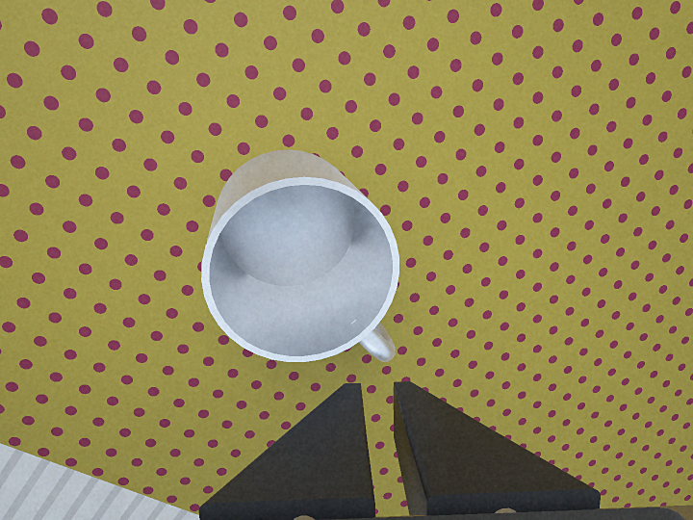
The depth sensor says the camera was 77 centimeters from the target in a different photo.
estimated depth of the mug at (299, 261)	28 centimeters
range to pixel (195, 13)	23 centimeters
